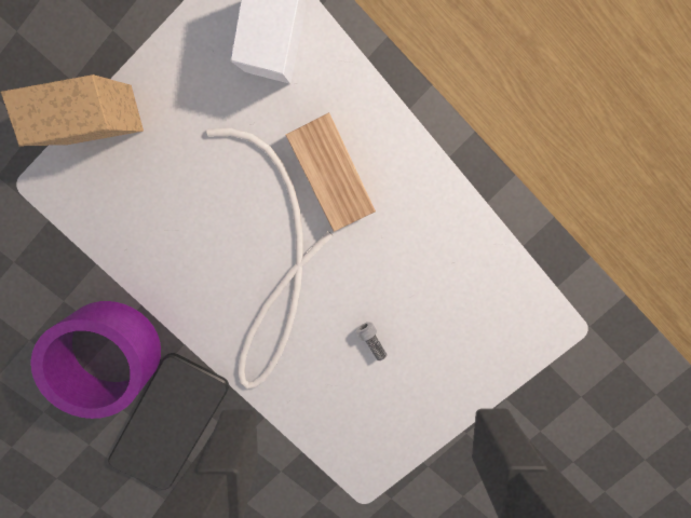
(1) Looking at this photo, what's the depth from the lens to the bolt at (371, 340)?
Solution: about 17.8in
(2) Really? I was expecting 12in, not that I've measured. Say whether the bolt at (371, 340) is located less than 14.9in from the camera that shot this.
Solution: no
